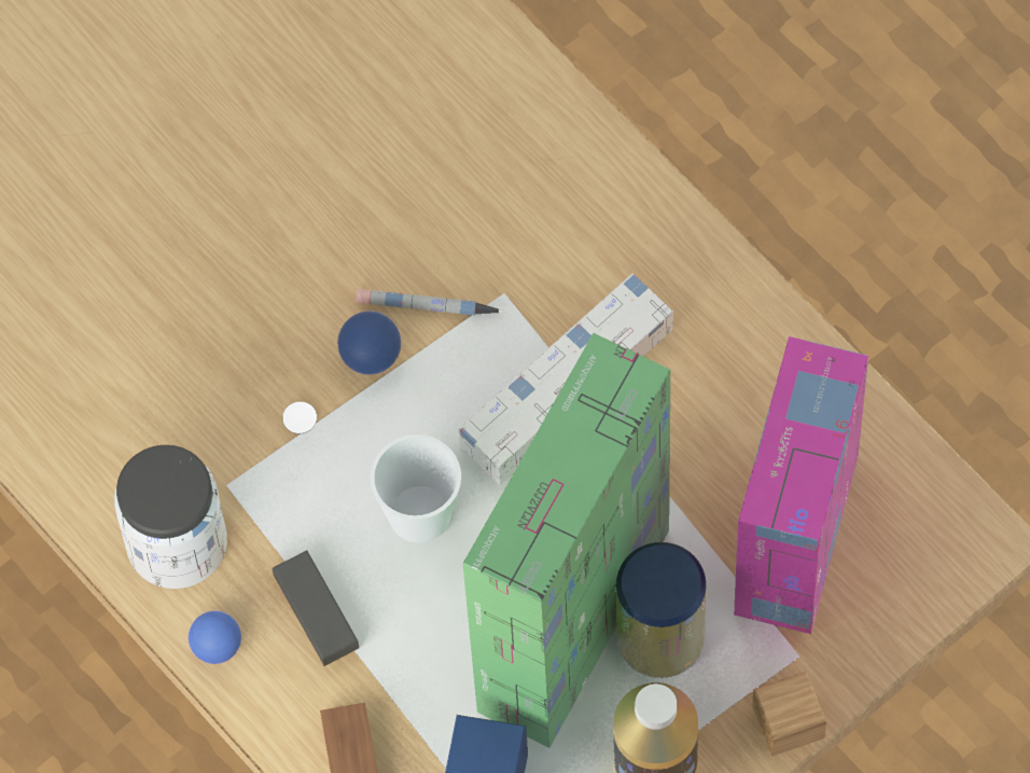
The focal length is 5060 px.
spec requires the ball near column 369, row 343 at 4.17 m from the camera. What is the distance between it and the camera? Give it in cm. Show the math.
Actual size ≈ 4.8 cm
Opposite edges: (346, 365), (391, 320)
Size in the image = √((391 - 346)² + (365 - 320)²) = 64 px
Depth = focal length × actual size / size in the image = 5060 × 4.8 / 64 = 379.5 cm
